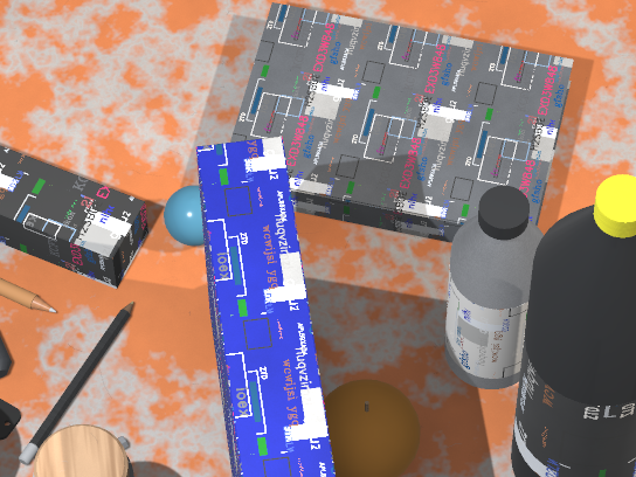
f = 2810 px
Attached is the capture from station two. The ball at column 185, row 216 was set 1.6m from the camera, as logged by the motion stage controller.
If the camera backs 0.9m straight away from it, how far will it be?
2.5m.
